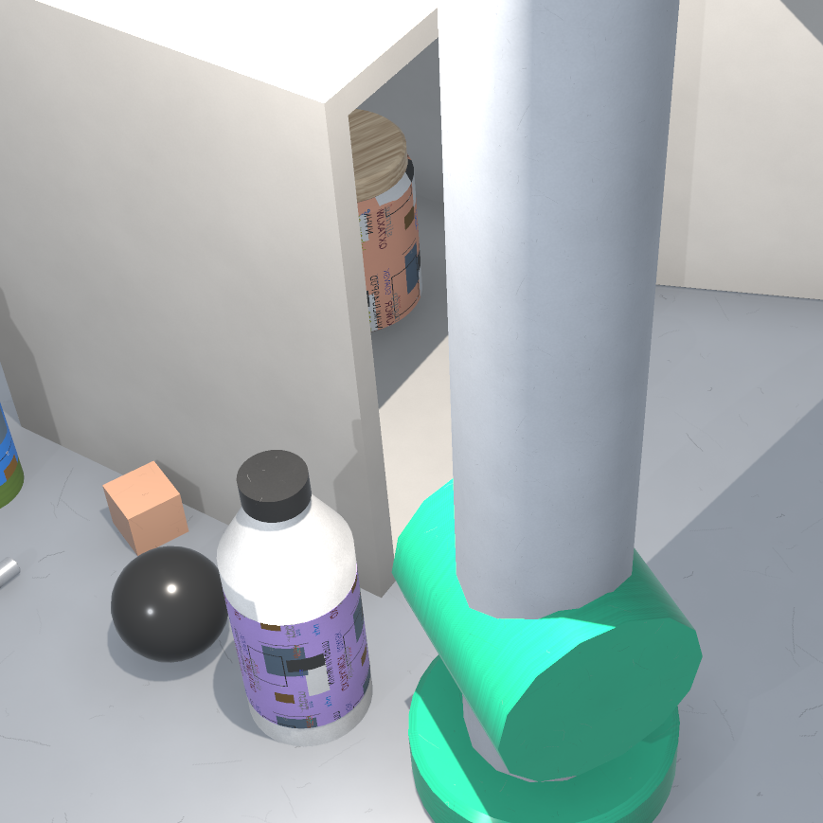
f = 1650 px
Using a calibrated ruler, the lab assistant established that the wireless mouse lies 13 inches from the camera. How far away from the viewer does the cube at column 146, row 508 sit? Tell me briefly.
33.5 inches or so.
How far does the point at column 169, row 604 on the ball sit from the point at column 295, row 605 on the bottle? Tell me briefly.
Looks like 4 inches.
